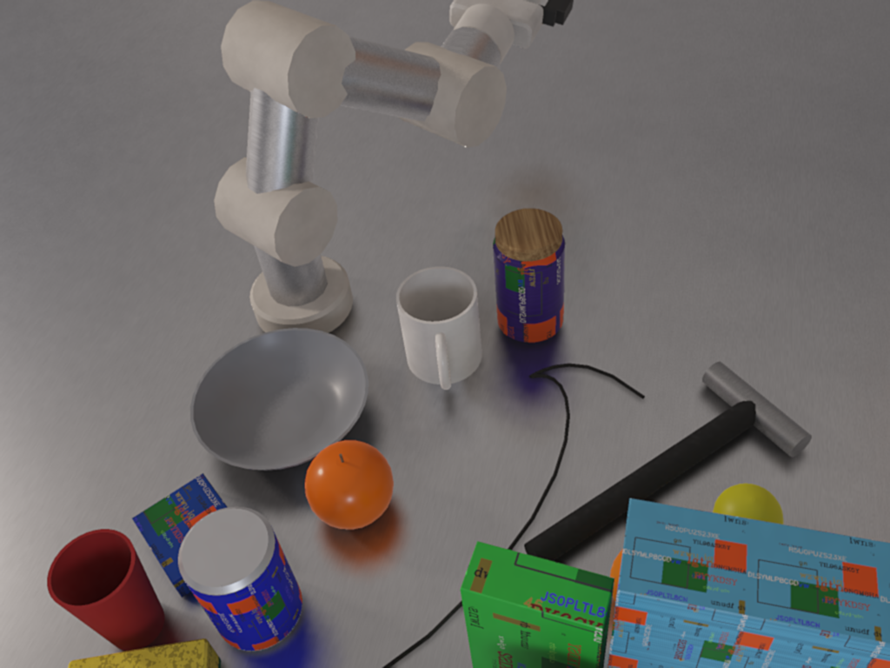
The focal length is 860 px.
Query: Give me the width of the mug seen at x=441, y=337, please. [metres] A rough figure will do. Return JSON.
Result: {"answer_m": 0.08}
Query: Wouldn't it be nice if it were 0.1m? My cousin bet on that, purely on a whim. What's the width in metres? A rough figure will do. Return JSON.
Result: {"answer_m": 0.08}
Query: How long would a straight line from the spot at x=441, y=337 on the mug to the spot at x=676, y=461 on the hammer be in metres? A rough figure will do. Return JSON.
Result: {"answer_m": 0.24}
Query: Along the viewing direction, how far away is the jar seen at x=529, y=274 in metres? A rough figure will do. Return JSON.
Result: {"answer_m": 0.83}
